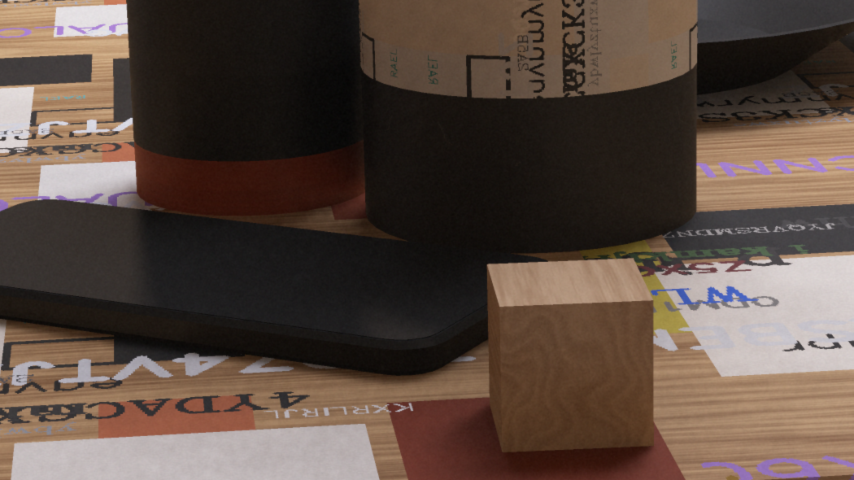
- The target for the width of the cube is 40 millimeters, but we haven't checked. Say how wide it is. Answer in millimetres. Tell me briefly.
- Around 35 millimeters, I'd say.
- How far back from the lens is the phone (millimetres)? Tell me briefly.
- It's 690 millimeters away.
